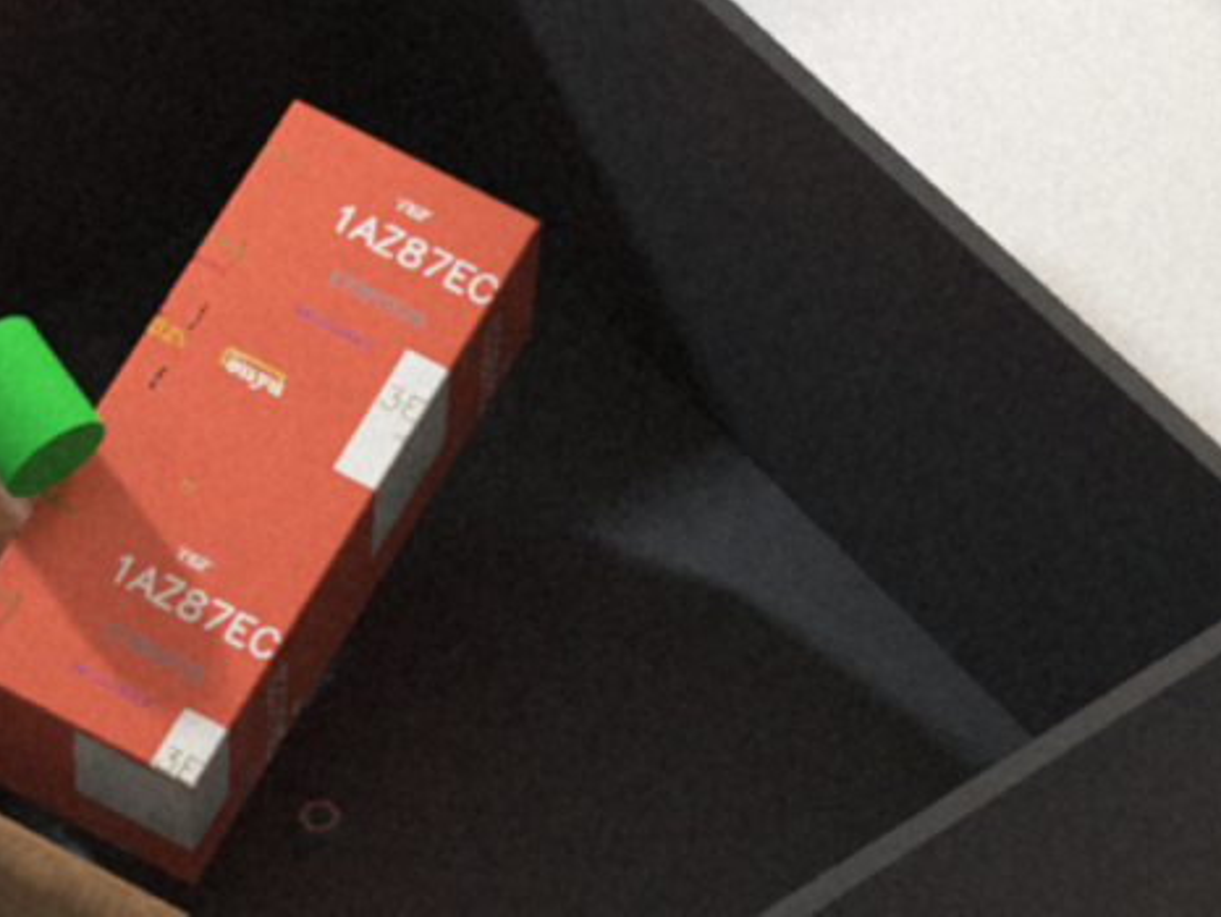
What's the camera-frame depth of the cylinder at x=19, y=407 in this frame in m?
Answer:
1.53m
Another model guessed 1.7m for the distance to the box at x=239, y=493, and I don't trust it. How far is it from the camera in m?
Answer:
1.55m
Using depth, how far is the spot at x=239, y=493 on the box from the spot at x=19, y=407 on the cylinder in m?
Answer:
0.06m
